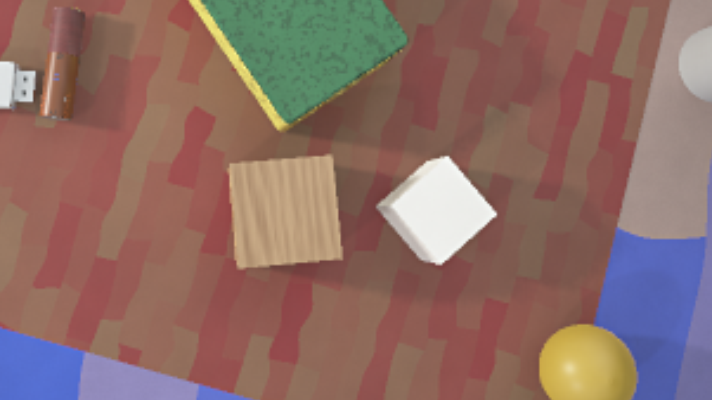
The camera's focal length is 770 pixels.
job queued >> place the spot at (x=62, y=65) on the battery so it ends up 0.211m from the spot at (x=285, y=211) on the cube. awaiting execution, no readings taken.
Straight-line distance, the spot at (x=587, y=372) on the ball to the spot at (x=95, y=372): 0.213m.
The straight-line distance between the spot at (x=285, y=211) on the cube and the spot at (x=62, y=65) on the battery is 0.12m.
